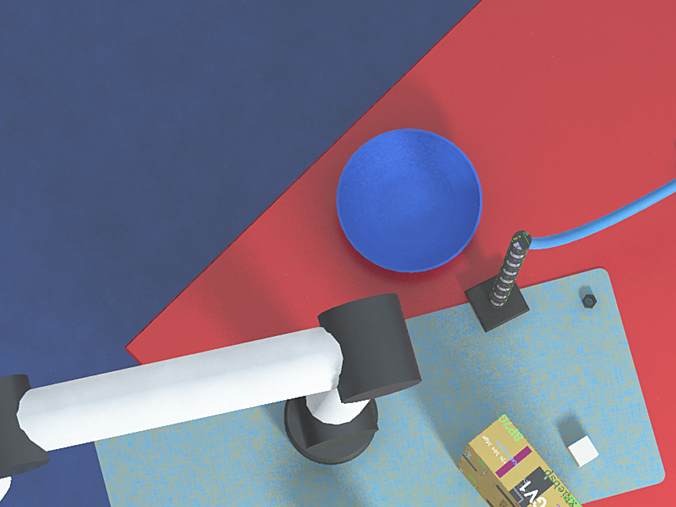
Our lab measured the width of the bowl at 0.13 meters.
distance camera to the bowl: 2.84 meters
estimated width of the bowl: 0.13 meters
